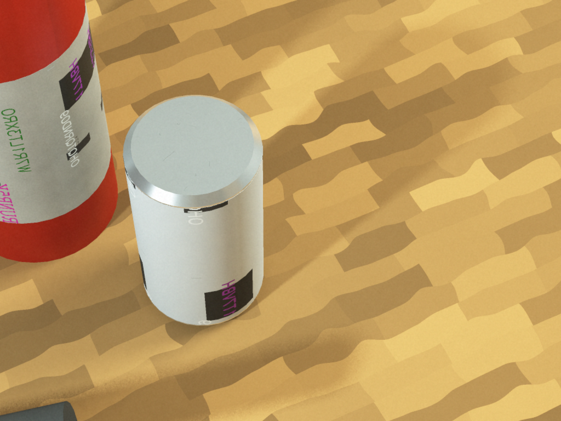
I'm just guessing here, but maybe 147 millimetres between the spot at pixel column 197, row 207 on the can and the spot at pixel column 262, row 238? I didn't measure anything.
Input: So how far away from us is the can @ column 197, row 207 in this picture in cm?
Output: 58.1
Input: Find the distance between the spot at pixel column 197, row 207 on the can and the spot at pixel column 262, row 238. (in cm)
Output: 8.3
